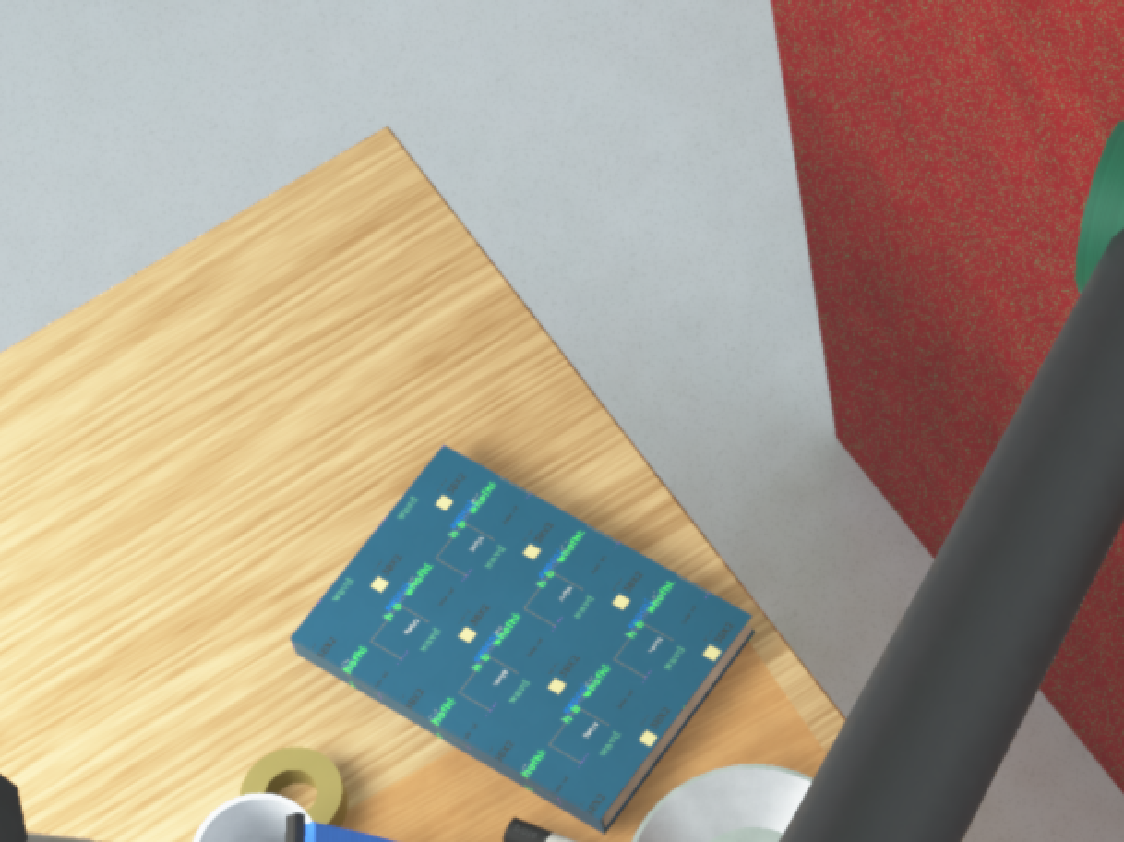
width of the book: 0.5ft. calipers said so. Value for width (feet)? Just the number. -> 0.5
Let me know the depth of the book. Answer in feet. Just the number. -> 7.1
